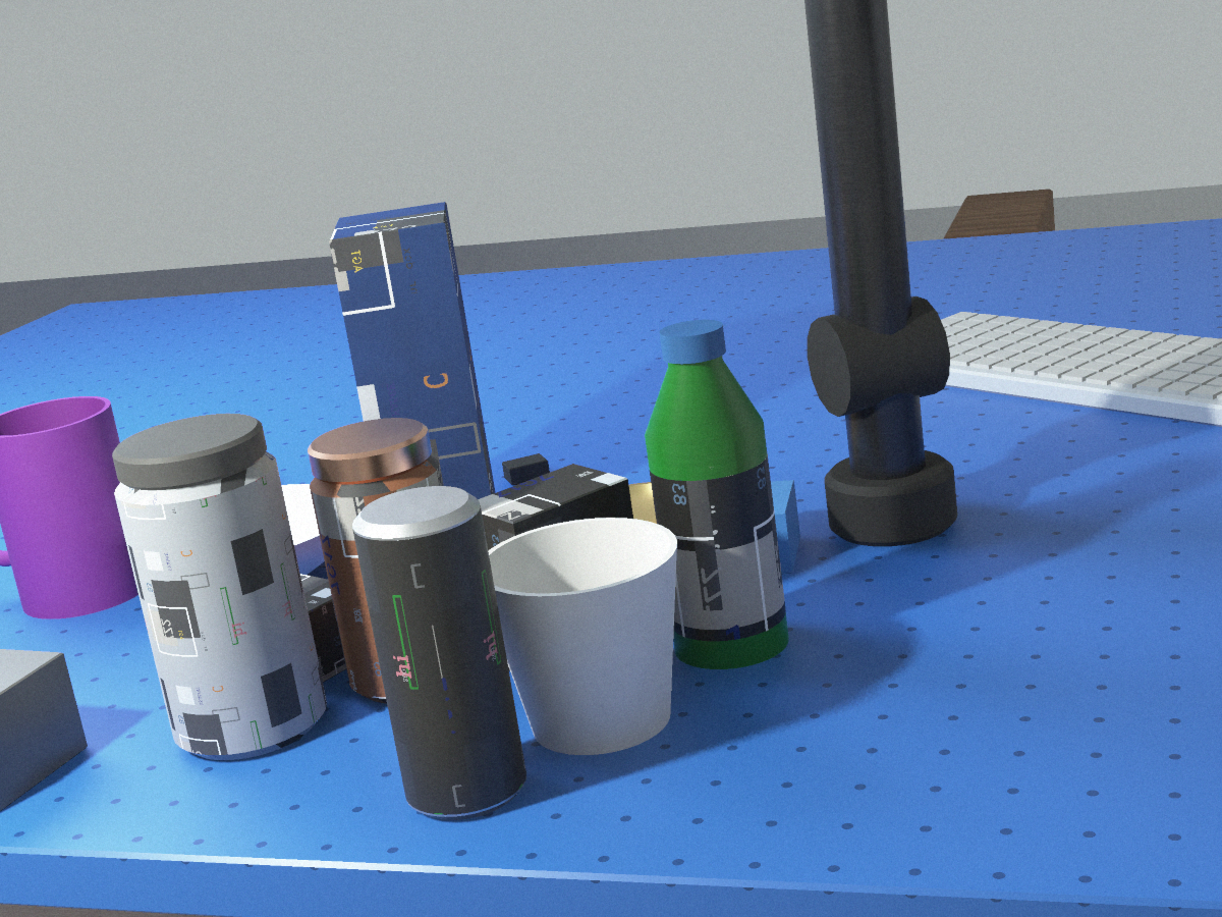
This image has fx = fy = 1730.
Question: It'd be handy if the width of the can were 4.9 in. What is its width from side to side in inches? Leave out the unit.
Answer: 2

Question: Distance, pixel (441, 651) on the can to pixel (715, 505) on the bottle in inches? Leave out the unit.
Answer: 6.6

